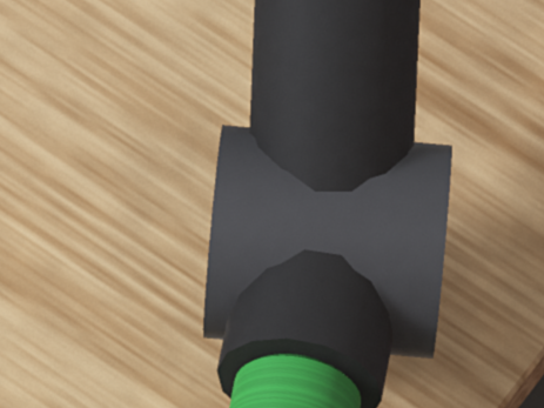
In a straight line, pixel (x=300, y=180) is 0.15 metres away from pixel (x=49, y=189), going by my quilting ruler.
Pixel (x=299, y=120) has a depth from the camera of 1.84 metres.
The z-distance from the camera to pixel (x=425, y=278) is 1.84 metres.
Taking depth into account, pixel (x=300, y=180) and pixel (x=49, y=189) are 0.15 metres apart.
